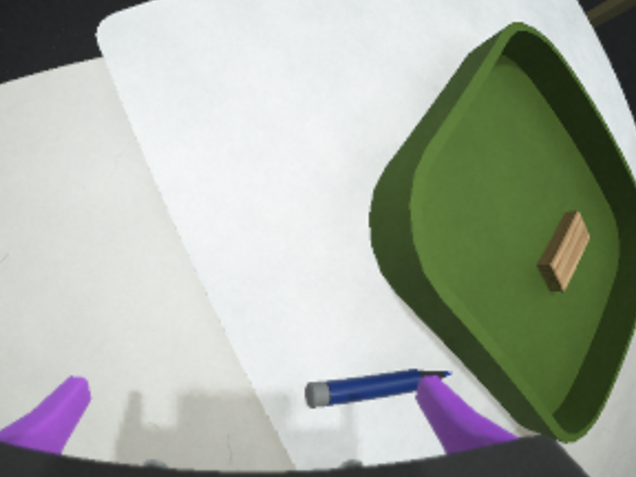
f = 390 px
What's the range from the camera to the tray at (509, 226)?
275 mm
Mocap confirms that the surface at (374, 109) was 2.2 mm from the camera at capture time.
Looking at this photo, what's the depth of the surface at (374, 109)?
It looks closer to 243 mm, so I'd double-check that 2.2 mm.
